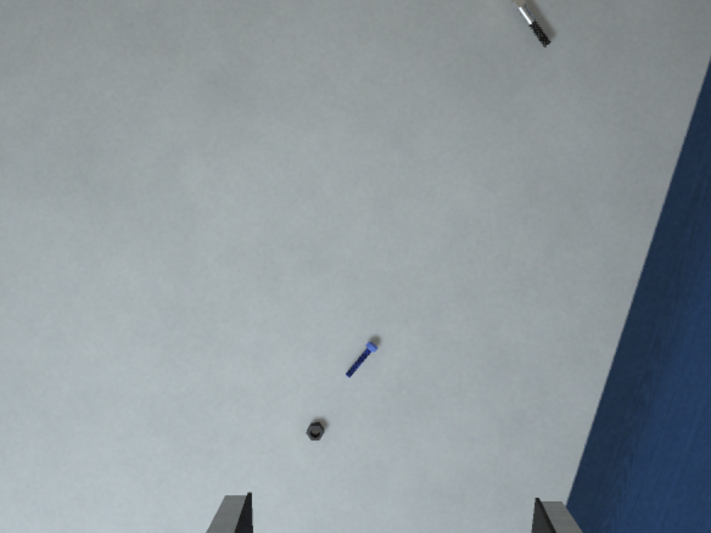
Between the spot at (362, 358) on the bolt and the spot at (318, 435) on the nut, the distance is 6 centimeters.
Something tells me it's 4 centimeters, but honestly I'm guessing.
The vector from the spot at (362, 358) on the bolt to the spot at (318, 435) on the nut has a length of 6 centimeters.
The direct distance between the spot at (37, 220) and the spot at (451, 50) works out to 25 centimeters.
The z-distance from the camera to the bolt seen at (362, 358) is 35 centimeters.
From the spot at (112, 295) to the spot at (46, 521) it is 16 centimeters.
